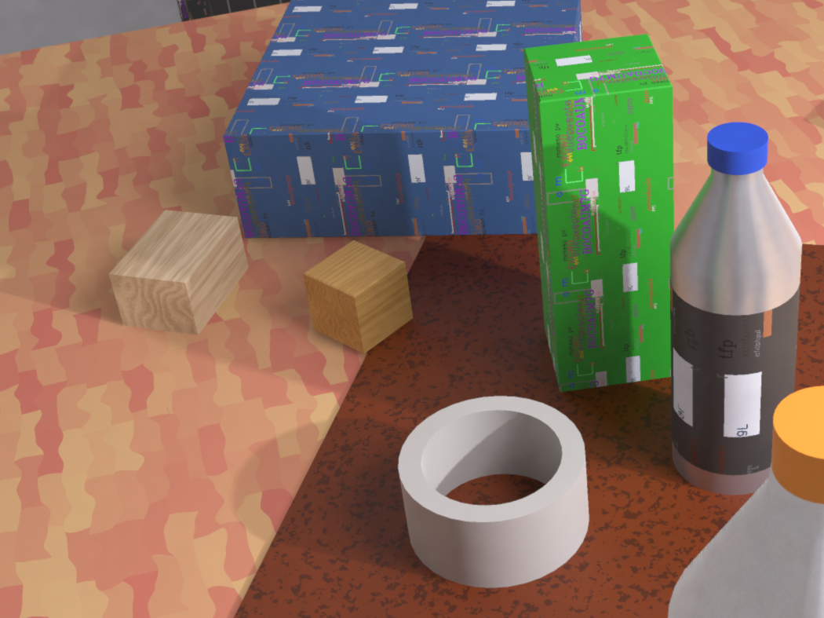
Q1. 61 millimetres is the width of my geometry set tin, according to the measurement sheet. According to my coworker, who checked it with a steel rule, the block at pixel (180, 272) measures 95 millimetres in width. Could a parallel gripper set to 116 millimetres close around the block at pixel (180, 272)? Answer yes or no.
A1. yes

